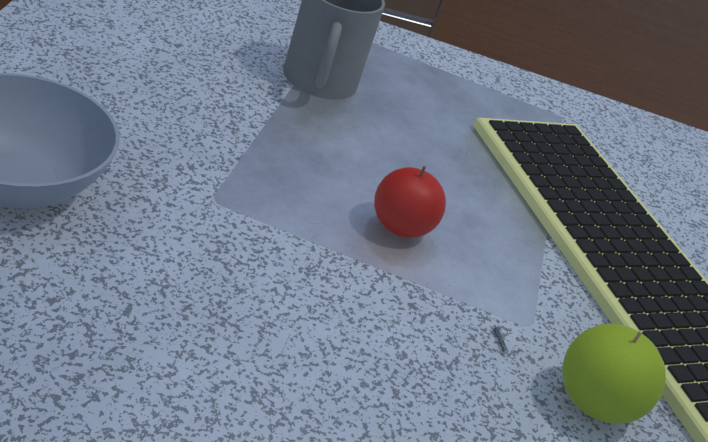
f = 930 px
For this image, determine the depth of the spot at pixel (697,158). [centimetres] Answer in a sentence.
That's 108.6 centimeters.
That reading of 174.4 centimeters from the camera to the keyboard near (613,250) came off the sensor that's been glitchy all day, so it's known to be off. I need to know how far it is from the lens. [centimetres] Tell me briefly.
Close to 84.7 centimeters.
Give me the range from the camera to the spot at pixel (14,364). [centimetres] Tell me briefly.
Approximately 57.9 centimeters.
